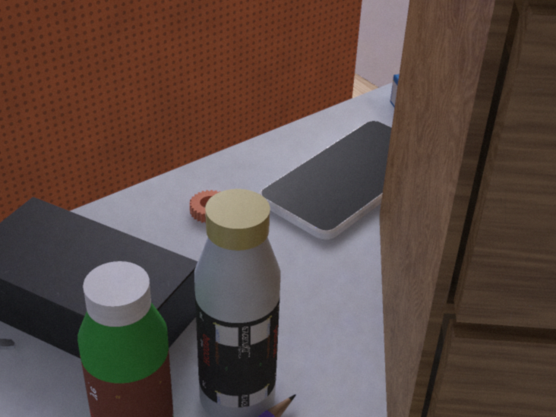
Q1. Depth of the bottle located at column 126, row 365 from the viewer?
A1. 0.39 m.

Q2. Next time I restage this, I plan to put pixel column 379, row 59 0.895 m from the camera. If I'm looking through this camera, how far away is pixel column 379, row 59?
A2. 2.317 m.

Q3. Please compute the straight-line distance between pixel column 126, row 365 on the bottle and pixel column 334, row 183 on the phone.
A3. 0.274 m.

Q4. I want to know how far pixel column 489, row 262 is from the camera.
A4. 0.308 m.

